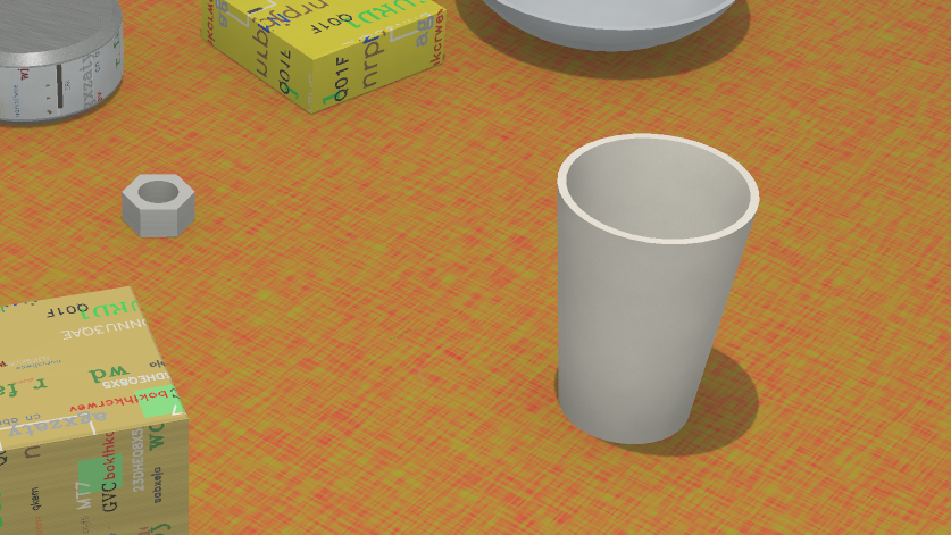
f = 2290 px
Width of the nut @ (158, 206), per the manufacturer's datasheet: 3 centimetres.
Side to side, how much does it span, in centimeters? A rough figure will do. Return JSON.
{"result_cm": 3}

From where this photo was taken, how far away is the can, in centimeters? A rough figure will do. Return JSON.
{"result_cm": 99}

